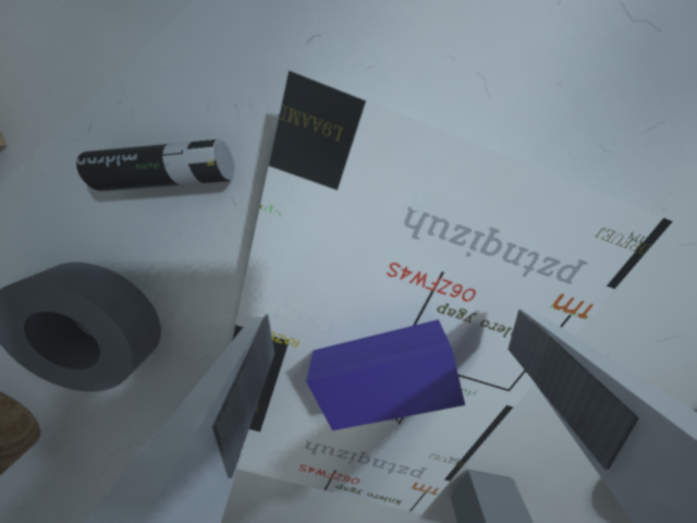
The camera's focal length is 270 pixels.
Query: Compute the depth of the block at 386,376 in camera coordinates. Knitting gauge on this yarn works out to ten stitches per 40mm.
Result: 98mm
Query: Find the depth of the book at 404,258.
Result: 98mm
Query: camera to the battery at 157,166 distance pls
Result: 92mm
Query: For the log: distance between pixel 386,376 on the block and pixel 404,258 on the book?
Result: 43mm
